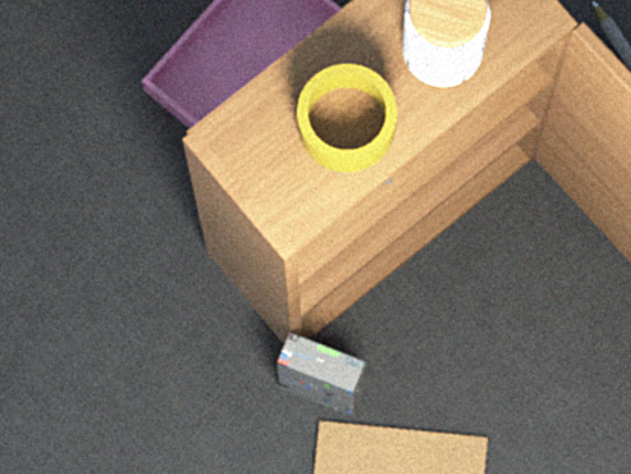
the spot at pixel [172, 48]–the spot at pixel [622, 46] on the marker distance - 1.7 feet
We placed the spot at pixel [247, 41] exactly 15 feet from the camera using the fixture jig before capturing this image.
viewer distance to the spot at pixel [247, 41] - 15 feet
